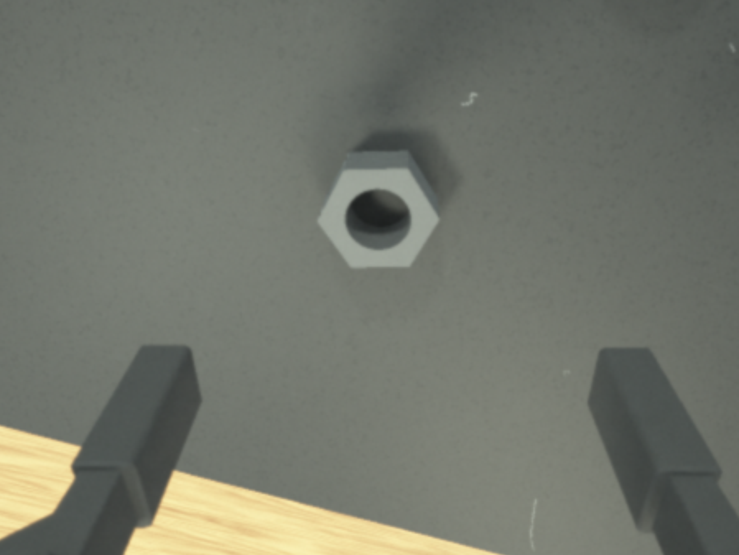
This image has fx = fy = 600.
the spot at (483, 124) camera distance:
7 inches.
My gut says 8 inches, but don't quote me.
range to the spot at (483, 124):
7 inches.
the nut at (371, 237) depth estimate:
8 inches.
